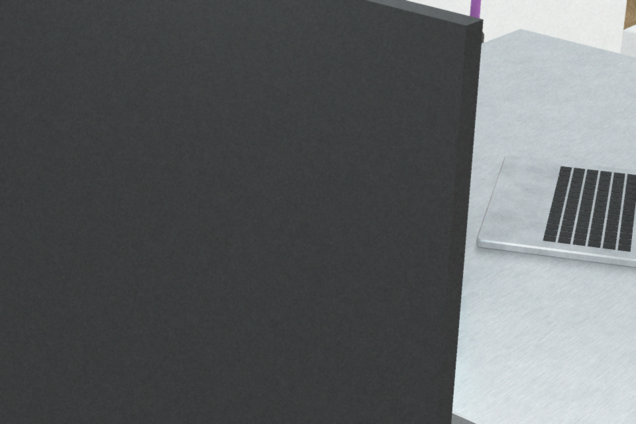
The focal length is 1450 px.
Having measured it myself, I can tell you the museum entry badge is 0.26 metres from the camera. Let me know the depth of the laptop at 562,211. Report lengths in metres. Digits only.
1.96

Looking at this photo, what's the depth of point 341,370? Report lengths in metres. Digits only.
1.12

